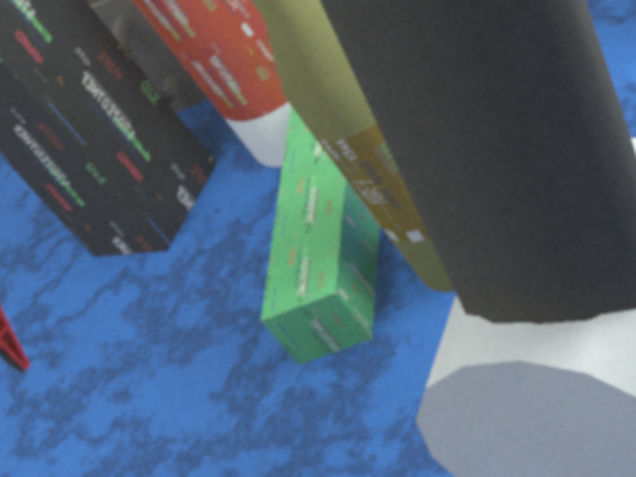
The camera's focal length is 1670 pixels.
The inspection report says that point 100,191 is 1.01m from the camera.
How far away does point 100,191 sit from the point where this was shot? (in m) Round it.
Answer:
That's given as 1.01m.
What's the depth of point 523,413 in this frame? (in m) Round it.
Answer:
The depth is 0.54m.
